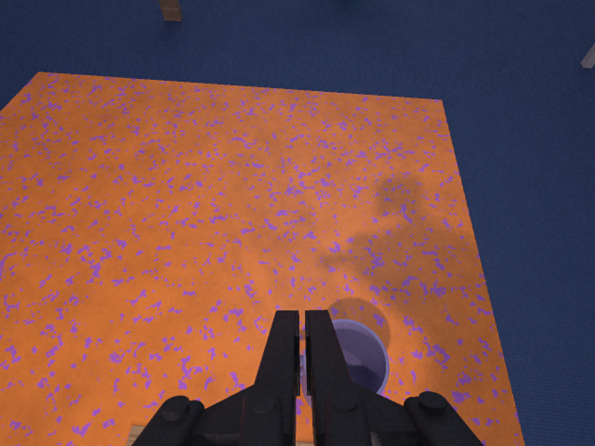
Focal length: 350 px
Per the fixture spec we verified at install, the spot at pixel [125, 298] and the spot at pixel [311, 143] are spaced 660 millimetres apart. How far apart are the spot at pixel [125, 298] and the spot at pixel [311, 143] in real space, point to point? 660 millimetres
